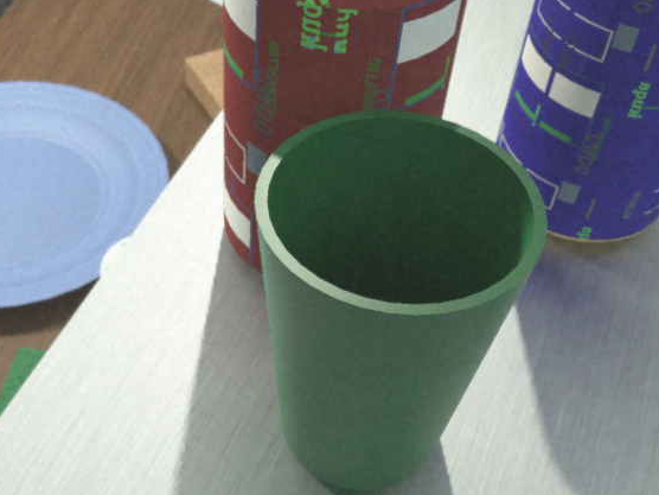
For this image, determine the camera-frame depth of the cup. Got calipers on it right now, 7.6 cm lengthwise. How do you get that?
Actual size ~ 7.6 cm, as given
Edges: (282, 429), (451, 121)
Apparent size = sqrt((451 - 282)**2 + (429 - 121)**2) = 351 px
Focal length ~ 990 px
Depth = focal length * actual size / apparent size = 990 * 7.6 / 351 = 21.4 cm
